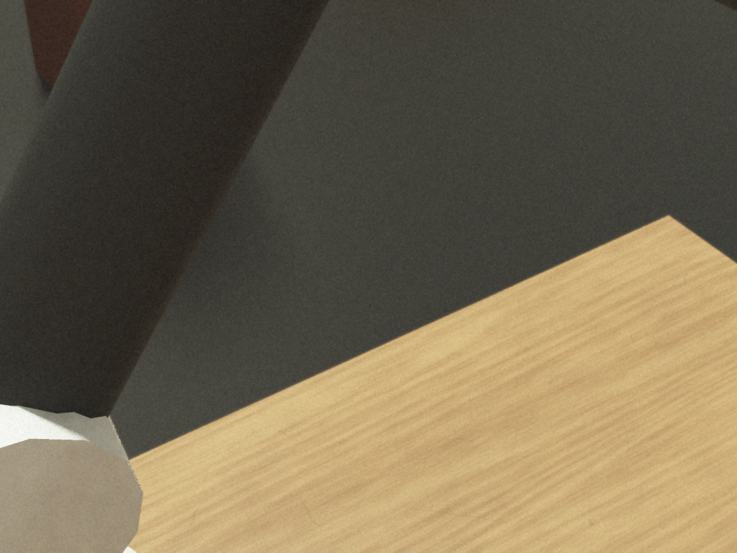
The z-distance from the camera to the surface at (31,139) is 329 millimeters.
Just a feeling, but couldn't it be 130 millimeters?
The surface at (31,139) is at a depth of 329 millimeters.
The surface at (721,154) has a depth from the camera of 2241 millimeters.
